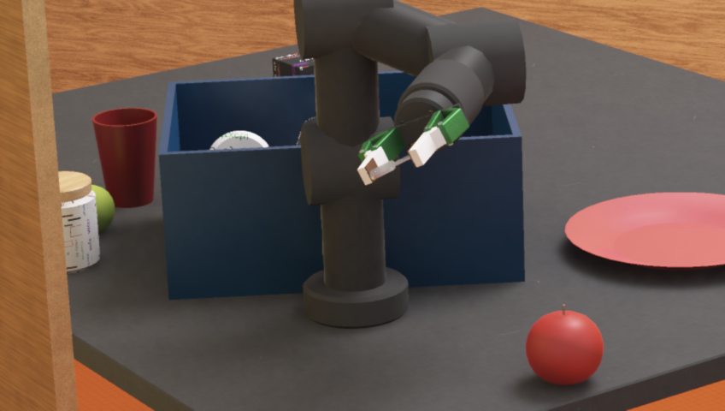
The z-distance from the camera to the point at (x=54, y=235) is 2.09 meters.
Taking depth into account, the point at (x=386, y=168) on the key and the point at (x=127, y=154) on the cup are 0.77 meters apart.
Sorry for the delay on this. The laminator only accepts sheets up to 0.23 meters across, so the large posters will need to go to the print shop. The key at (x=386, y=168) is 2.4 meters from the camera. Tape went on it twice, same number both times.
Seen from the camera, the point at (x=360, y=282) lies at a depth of 2.72 meters.
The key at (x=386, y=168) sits 2.4 meters from the camera.
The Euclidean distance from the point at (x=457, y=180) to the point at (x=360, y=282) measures 0.17 meters.
